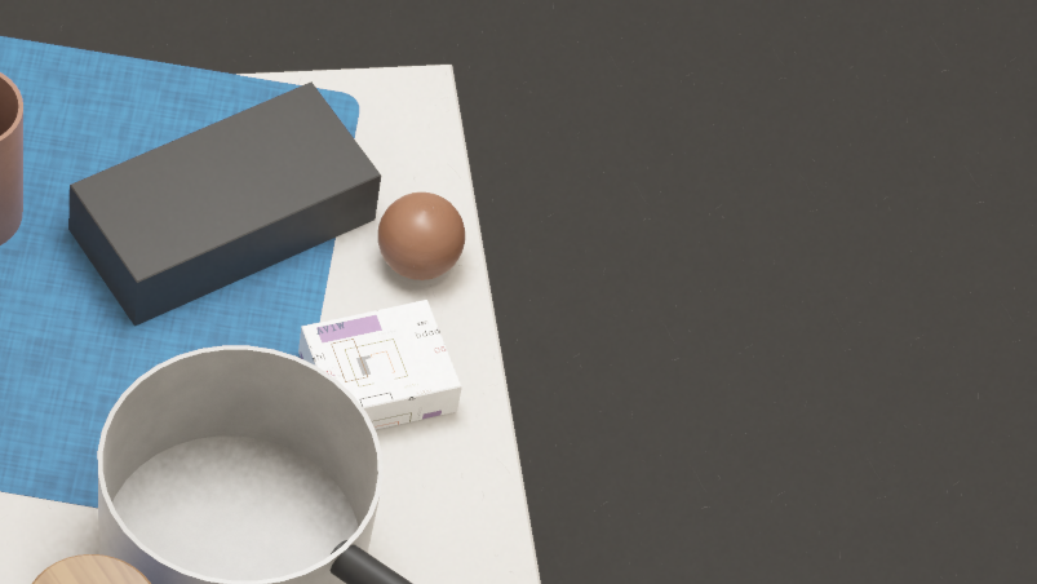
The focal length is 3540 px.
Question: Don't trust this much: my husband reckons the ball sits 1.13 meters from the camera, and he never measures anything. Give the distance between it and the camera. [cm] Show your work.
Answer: Real size ≈ 5.5 cm
Opposite edges: (377, 235), (464, 235)
Size in the image = 464 - 377 = 87 px
Depth = focal length * real size / size in the image = 3540 * 5.5 / 87 = 223.8 cm
